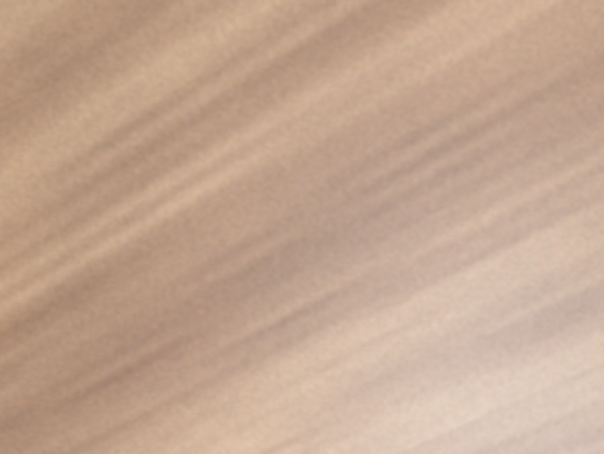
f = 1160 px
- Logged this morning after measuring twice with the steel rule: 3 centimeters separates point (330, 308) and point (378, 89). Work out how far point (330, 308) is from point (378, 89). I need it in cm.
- 3 centimeters
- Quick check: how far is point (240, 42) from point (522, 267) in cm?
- 4 centimeters
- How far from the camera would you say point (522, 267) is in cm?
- 12.6 centimeters
